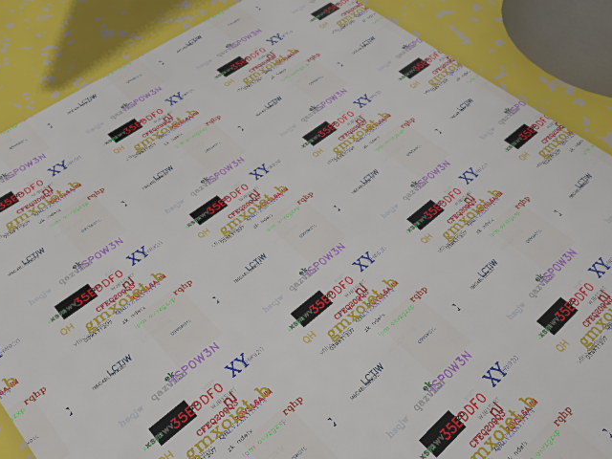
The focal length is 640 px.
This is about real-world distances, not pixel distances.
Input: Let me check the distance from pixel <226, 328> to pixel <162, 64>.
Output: 12.9 cm
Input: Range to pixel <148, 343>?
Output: 19.6 cm
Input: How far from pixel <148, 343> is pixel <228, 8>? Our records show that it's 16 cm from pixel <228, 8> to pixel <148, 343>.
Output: 16 cm
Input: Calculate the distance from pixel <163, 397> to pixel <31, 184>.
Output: 9.4 cm
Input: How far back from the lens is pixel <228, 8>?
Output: 27.8 cm
